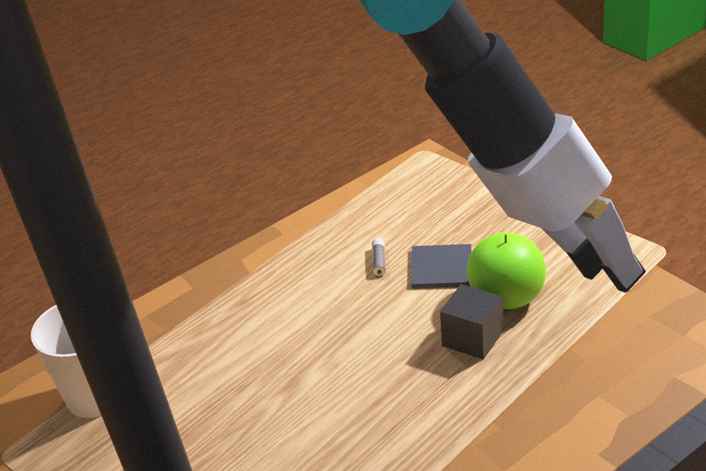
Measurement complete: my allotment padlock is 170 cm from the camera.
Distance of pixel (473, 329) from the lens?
Approximately 120.1 cm
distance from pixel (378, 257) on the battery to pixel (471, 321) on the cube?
Approximately 17.9 cm
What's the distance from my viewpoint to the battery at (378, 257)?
Approximately 134 cm
